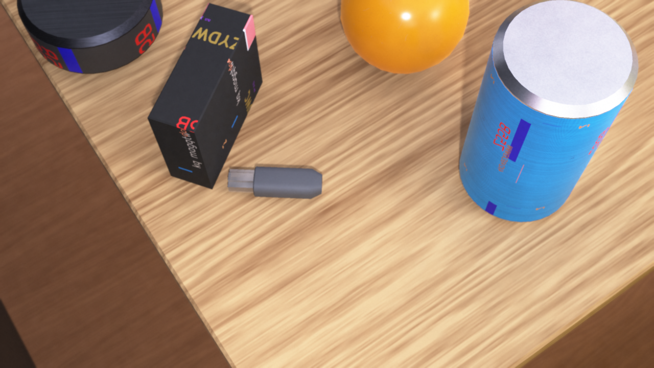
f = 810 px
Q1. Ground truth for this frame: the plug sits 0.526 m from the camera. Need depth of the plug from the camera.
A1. The stated value is 0.526 m.

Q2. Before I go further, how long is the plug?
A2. 0.062 m end to end.

